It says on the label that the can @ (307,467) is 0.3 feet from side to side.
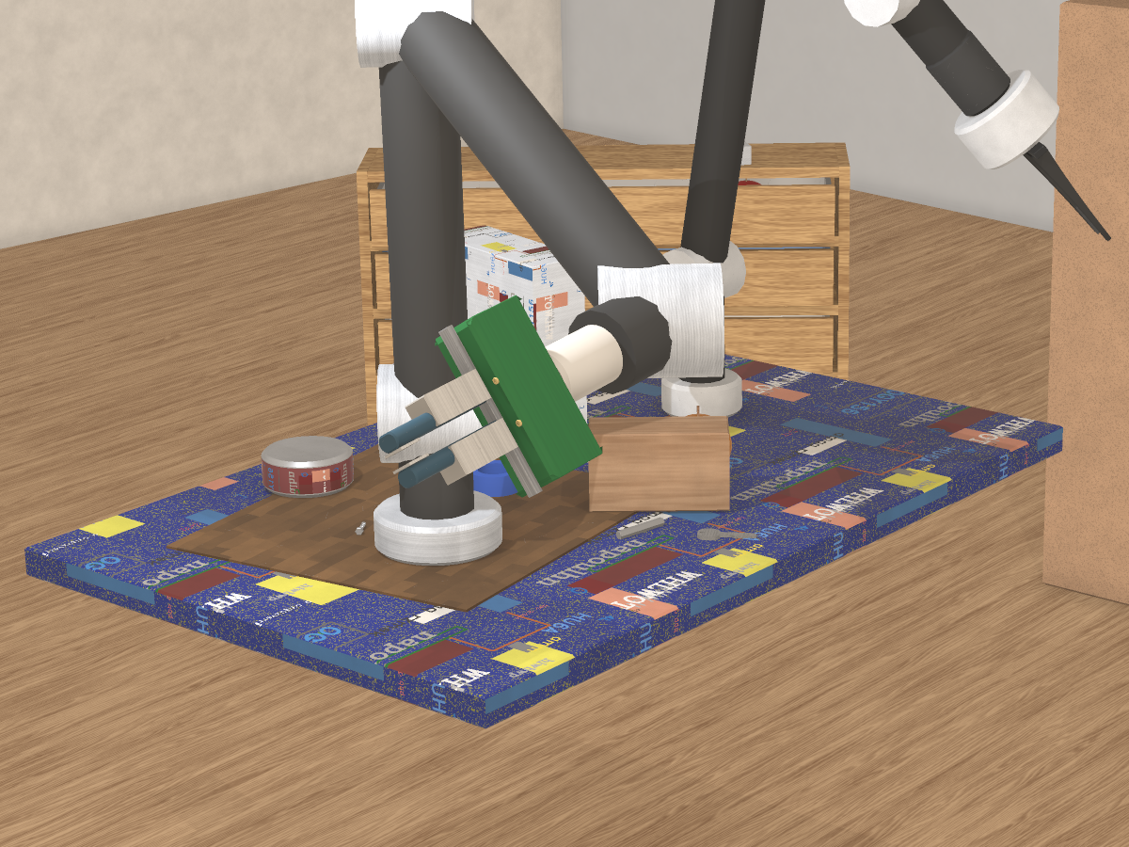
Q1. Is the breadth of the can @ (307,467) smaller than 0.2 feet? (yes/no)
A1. No.

